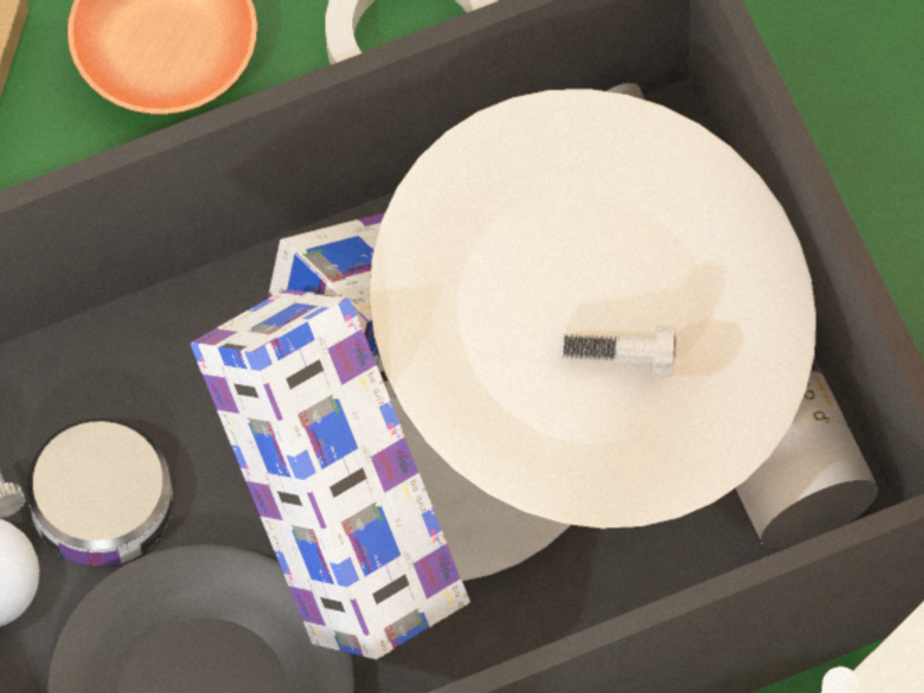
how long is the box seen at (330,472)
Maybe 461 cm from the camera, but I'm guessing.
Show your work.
Depth ≈ 330.9 cm
Endpoints: (262, 302), (401, 643)
Apparent size = √((401 - 262)² + (643 - 302)²) = 368 px
Focal length ≈ 5760 px
True size = depth · apparent size / focal length = 330.9 · 368 / 5760 = 21.1 cm
